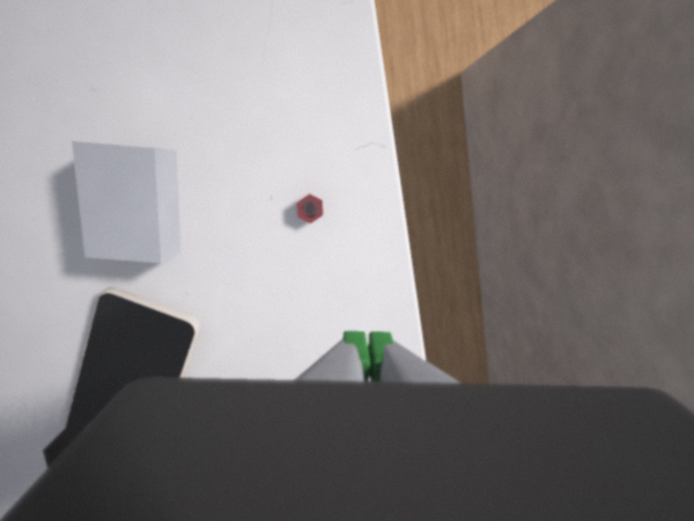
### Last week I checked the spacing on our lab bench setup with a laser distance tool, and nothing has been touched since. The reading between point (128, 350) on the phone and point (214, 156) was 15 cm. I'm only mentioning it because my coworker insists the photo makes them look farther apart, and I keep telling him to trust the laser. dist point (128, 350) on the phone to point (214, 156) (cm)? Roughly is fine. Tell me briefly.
15 cm, going by the figure you gave.

